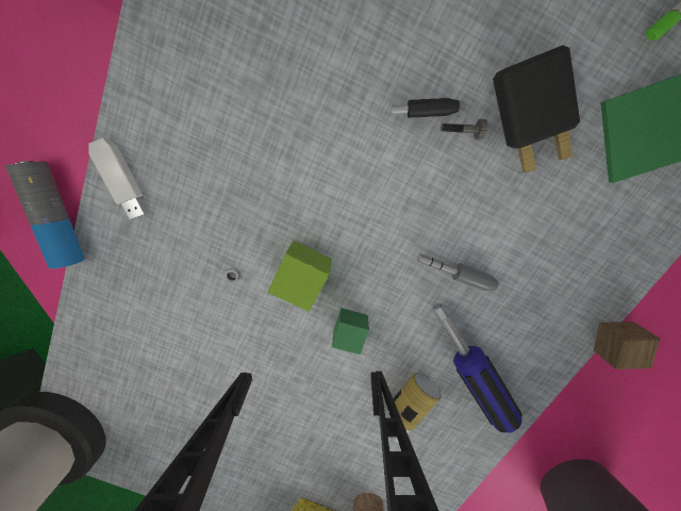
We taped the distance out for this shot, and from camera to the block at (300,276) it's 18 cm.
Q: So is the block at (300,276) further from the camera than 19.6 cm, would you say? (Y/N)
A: N.
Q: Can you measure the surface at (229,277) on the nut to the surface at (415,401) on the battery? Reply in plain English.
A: Straight line: 14.4 cm.
